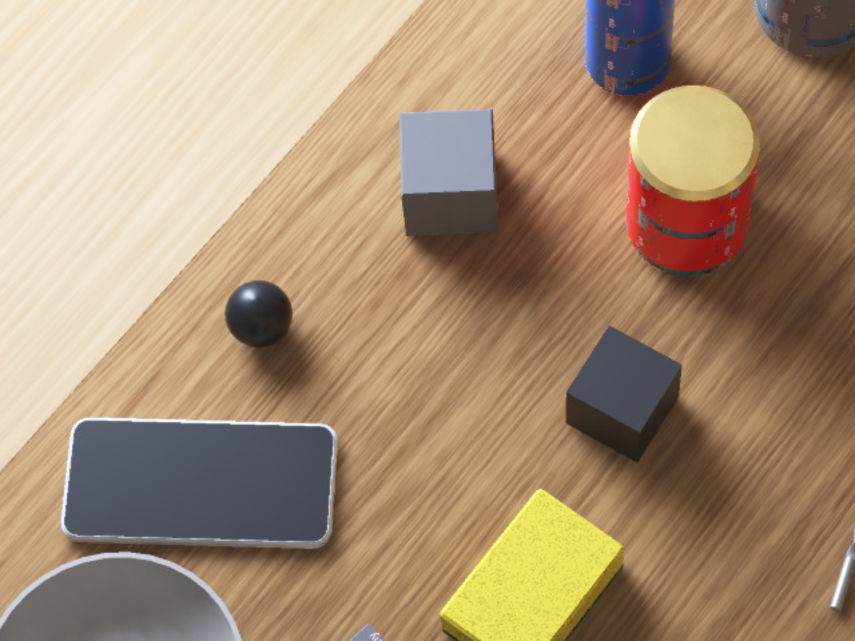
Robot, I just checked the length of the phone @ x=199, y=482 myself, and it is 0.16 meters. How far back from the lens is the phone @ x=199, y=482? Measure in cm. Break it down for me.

Actual size ≈ 16.0 cm, as given
Edge pixels: (65, 479), (334, 486)
Size in the image = √((334 - 65)² + (486 - 479)²) = 269 px
Focal length ≈ 2700 px
Depth = focal length · actual size / size in the image = 2700 · 16.0 / 269 = 160.6 cm
